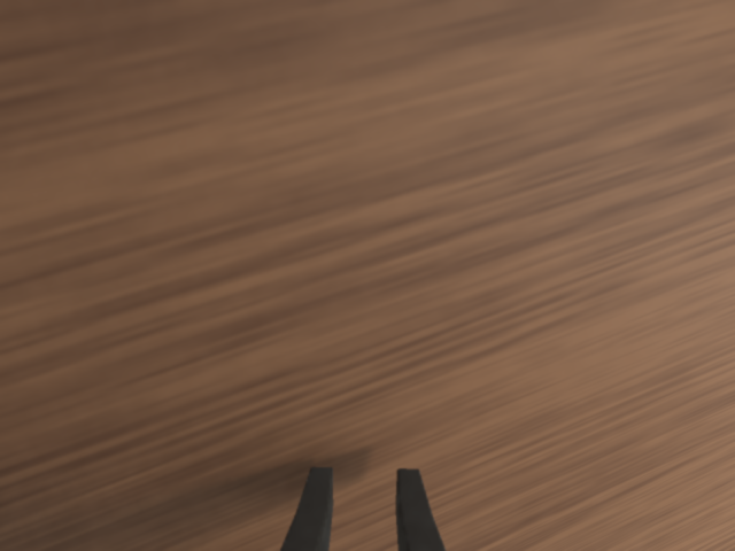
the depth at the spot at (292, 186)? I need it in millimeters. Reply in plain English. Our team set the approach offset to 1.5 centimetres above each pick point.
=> The spot at (292, 186) has a depth from the camera of 105 mm.
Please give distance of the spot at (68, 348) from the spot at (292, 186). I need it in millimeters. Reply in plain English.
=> The Euclidean distance from the spot at (68, 348) to the spot at (292, 186) measures 61 mm.
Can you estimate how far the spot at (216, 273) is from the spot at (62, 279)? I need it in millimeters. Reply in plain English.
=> The vector from the spot at (62, 279) to the spot at (216, 273) has a length of 30 mm.
